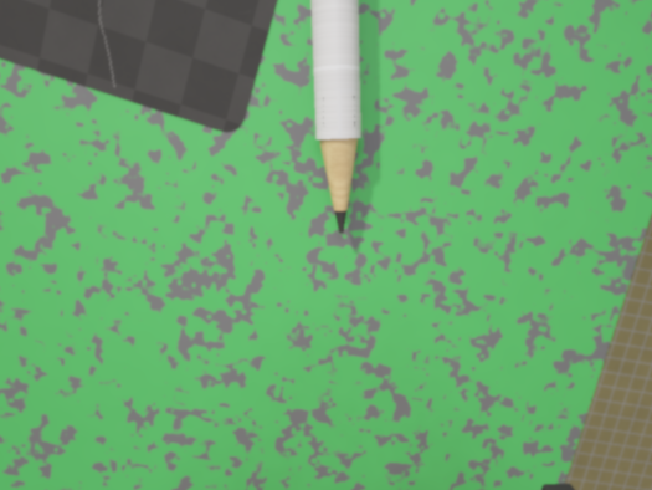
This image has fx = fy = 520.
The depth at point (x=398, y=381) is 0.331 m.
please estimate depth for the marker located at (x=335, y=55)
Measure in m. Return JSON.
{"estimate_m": 0.268}
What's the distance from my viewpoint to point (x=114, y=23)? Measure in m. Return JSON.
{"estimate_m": 0.284}
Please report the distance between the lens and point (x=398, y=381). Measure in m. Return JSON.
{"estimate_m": 0.331}
